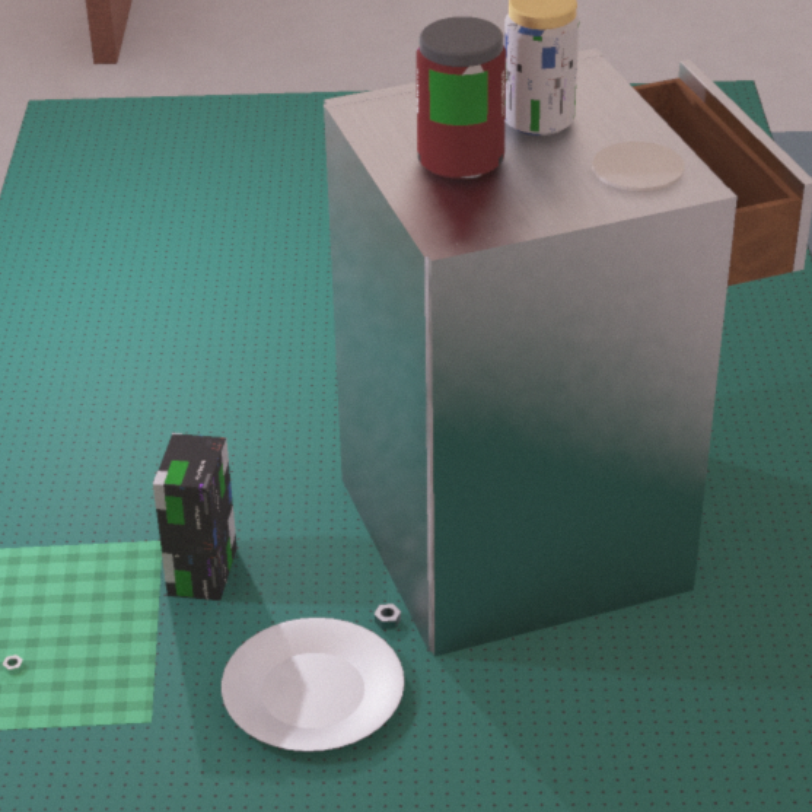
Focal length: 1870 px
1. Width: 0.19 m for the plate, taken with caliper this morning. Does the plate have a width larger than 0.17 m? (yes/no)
yes
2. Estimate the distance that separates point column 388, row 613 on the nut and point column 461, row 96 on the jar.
0.6 m
